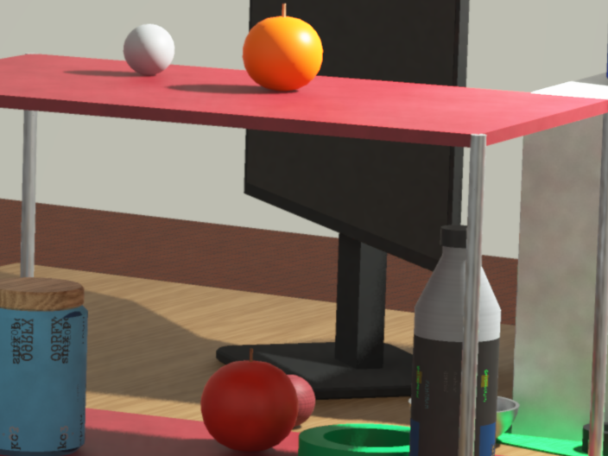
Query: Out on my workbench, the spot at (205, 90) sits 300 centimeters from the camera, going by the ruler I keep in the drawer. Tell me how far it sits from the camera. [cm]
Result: 300 centimeters
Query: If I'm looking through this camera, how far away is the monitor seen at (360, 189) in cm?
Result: 341 centimeters
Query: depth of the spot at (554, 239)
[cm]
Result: 320 centimeters
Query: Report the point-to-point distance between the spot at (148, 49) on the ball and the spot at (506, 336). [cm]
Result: 75 centimeters
